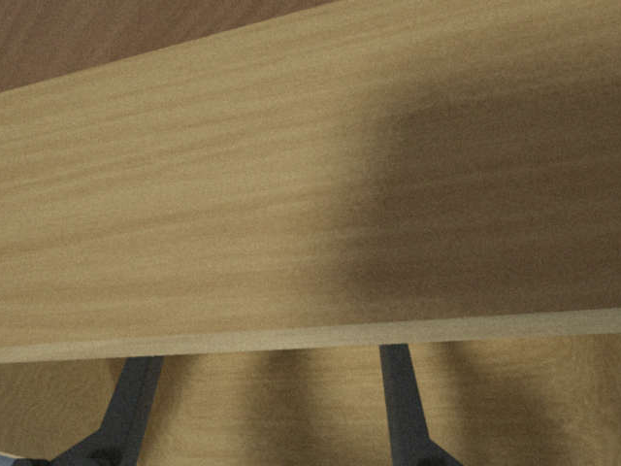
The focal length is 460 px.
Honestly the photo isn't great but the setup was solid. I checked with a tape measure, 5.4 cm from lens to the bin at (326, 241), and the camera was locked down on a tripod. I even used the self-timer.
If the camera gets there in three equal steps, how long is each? It works out to 1.8 cm.
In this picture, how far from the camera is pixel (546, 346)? The depth is 18.2 cm.
